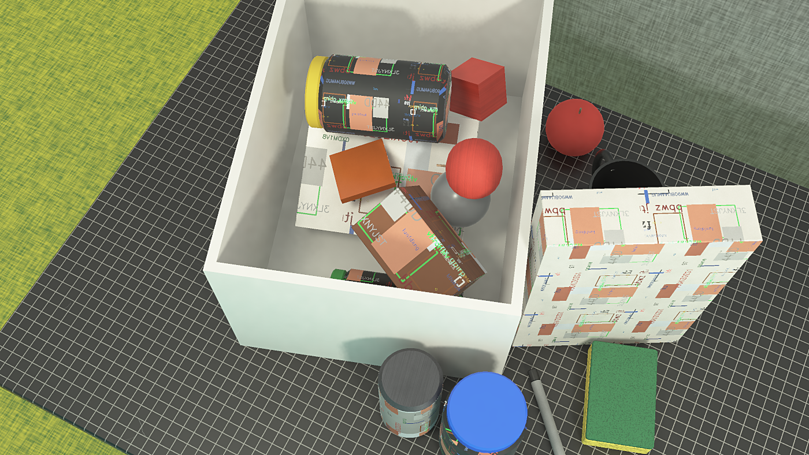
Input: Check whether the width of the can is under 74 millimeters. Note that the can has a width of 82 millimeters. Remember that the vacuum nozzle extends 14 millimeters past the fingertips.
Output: no
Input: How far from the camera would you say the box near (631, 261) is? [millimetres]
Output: 1094 millimeters
